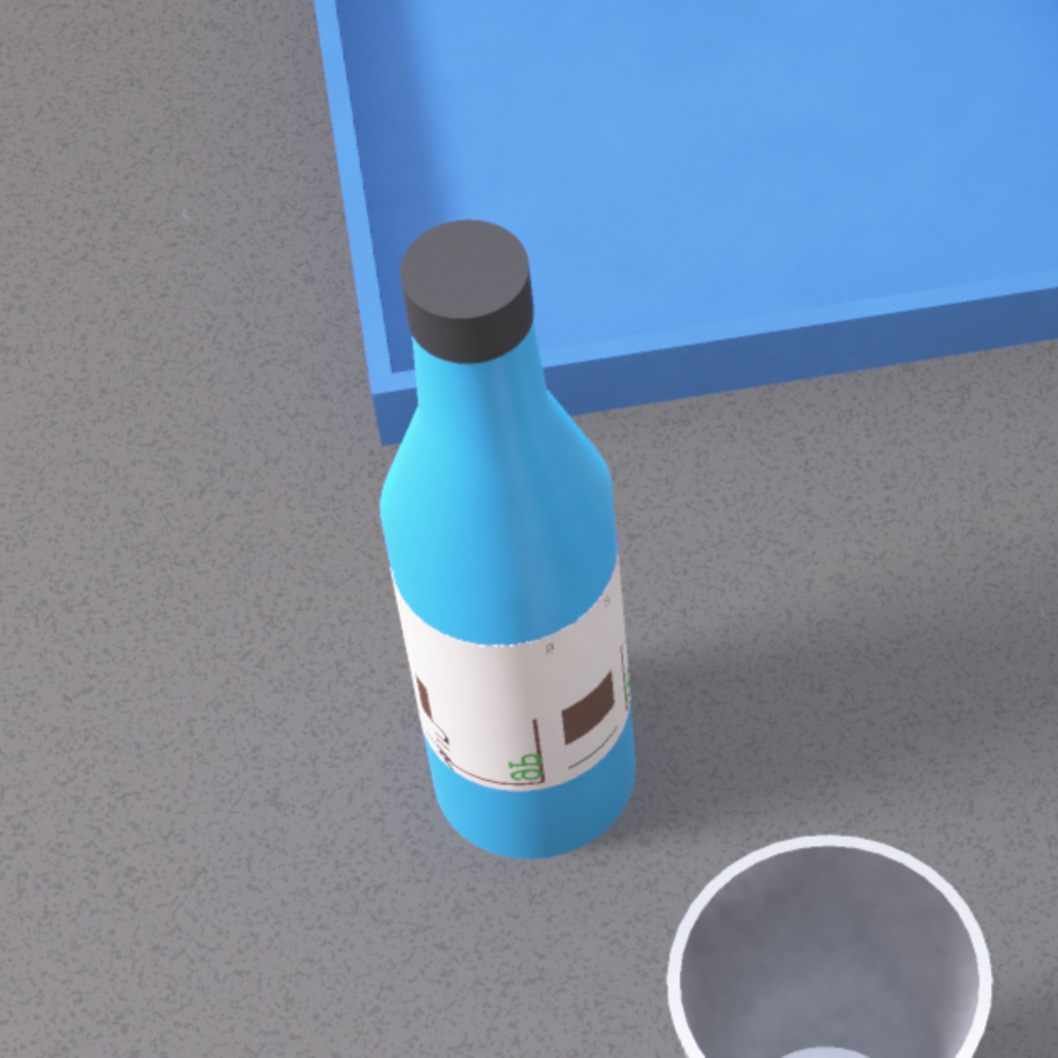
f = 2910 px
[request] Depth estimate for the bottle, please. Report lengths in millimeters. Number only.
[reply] 729
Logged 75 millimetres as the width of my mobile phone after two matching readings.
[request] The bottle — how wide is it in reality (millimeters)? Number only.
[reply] 58
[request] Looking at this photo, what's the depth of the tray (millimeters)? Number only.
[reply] 1015
